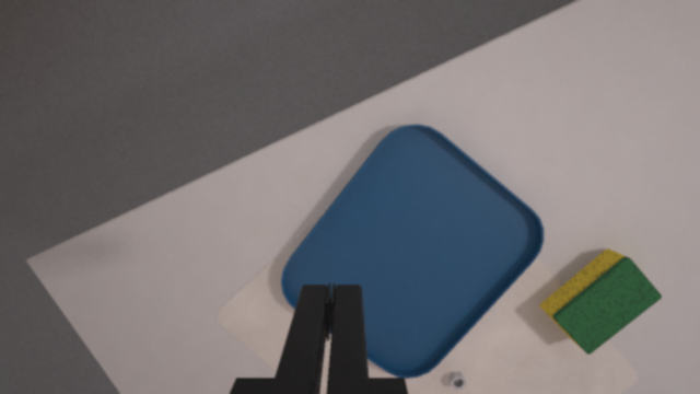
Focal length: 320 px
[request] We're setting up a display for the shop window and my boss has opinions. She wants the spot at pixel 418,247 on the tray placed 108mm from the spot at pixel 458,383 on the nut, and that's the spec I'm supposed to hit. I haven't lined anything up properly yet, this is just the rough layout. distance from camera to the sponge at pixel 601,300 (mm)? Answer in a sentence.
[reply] It's roughly 320mm from the lens.
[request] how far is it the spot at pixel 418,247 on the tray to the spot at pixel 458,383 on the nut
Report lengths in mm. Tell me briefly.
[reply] 171mm
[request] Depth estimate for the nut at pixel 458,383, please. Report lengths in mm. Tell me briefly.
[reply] Around 364mm.
